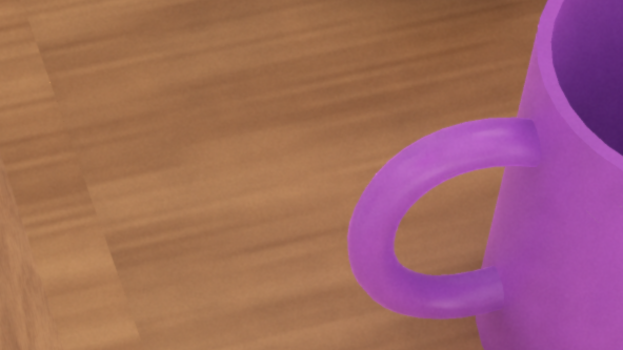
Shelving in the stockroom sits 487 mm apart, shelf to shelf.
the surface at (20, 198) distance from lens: 526 mm
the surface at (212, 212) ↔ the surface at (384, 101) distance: 57 mm
